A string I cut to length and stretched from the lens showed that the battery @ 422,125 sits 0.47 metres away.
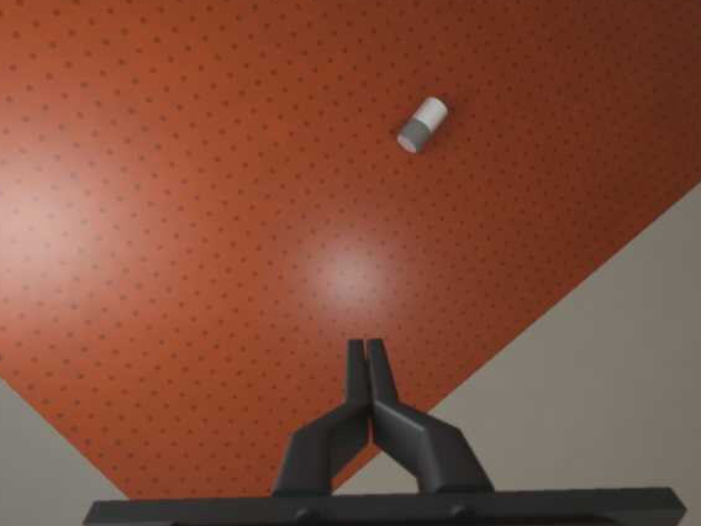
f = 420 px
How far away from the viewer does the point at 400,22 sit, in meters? 0.476 metres
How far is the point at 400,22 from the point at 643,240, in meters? 1.704 metres
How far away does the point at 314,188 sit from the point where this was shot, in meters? 0.472 metres
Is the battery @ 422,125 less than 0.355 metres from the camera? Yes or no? no
